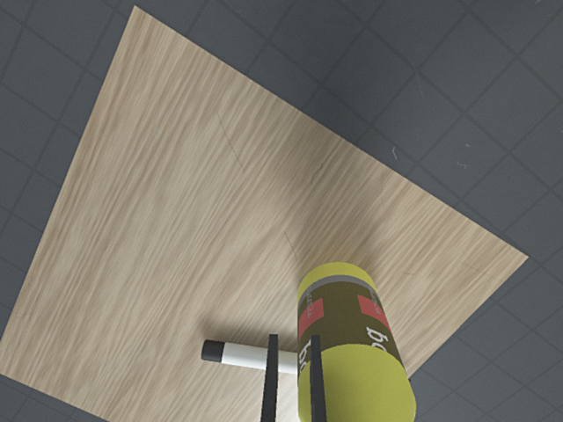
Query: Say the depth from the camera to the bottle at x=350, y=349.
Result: around 156 millimetres
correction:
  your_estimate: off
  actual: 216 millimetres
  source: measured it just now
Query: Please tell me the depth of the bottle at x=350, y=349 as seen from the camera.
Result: 216 millimetres
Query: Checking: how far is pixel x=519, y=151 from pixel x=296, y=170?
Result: around 167 millimetres
